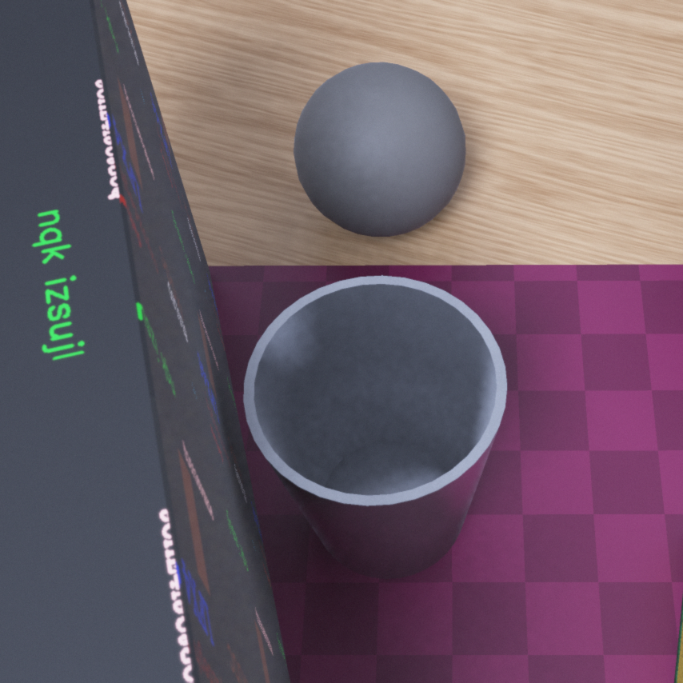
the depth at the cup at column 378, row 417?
Roughly 40.9 cm.
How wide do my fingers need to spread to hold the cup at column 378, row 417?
Looks like 7.4 cm.
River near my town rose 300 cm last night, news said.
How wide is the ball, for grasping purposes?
Approximately 6.4 cm.
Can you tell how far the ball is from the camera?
Around 42.3 cm.
